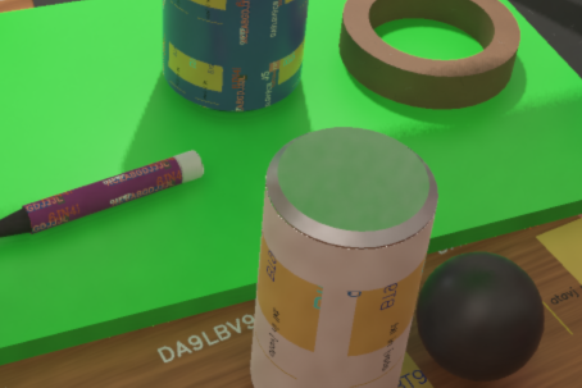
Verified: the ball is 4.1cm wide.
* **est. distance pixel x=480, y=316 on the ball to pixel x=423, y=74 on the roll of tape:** 13.7cm
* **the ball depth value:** 34.3cm
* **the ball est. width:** 4.1cm
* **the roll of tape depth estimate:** 45.6cm
